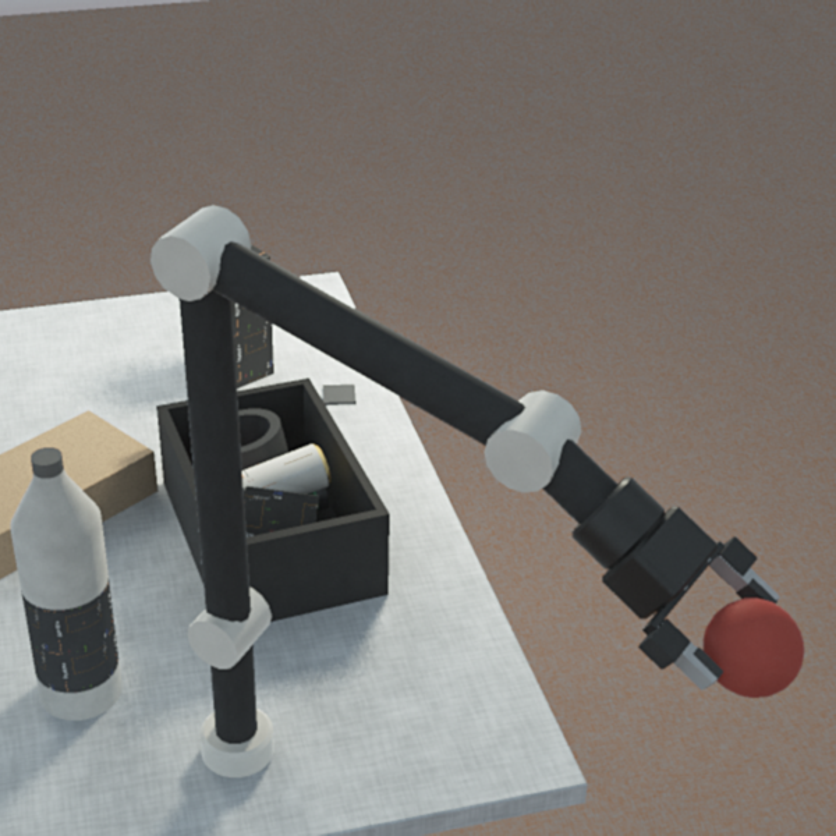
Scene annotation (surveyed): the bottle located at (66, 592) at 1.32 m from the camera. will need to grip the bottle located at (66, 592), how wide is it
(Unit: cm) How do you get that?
Depth = 132.0 cm, as given
Endpoints: (20, 589), (107, 577)
Apparent size = √((107 − 20)² + (589 − 577)²) = 88 px
Focal length ≈ 1450 px
Physical size = depth × apparent size / focal length = 132.0 × 88 / 1450 = 8.0 cm
